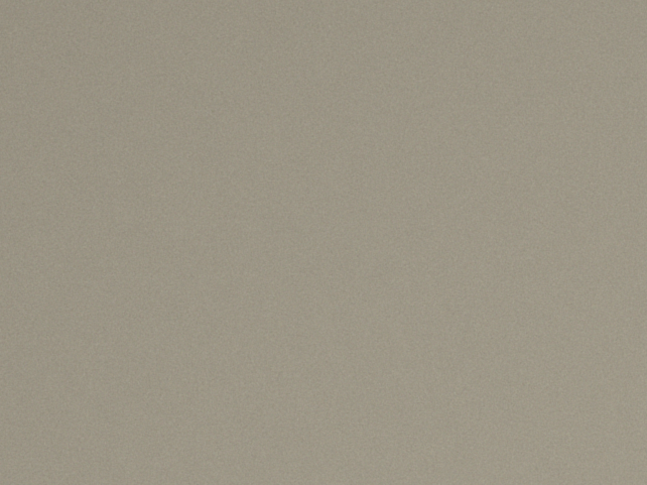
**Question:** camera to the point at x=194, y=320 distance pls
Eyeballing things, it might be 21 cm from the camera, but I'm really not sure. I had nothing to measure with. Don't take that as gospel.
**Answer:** Approximately 35.9 cm.

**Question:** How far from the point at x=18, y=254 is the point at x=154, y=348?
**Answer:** Approximately 3.1 cm.

